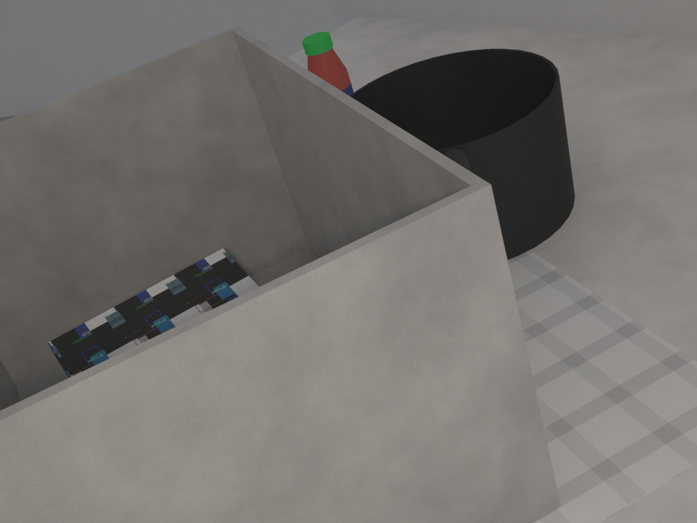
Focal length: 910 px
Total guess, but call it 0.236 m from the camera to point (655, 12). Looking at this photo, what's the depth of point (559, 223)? Around 0.772 m
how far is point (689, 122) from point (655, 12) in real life Around 0.228 m
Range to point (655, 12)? Around 1.035 m
